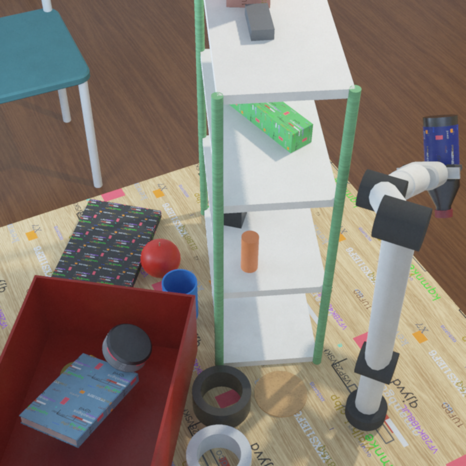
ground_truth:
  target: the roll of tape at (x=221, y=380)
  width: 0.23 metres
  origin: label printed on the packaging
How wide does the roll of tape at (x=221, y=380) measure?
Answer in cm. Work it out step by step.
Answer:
Physical span ≈ 23.0 cm (from the question)
So the width is 23.0 cm.
